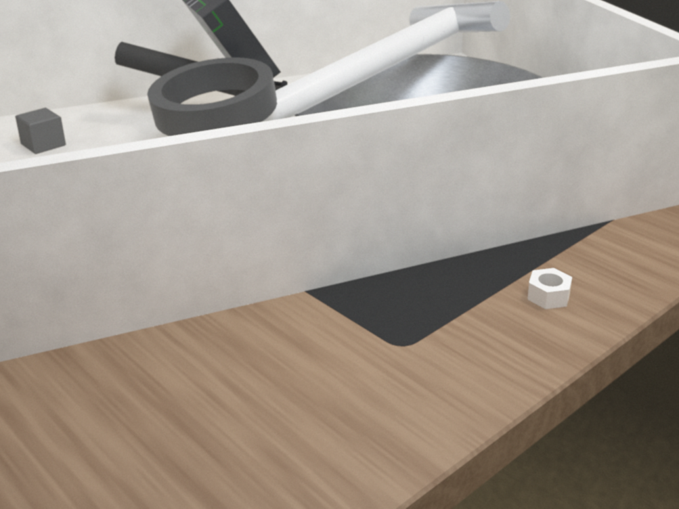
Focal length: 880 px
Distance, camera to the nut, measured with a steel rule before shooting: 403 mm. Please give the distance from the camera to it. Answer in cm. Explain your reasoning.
Depth = 40.3 cm (as stated)
So the depth is 40.3 cm.
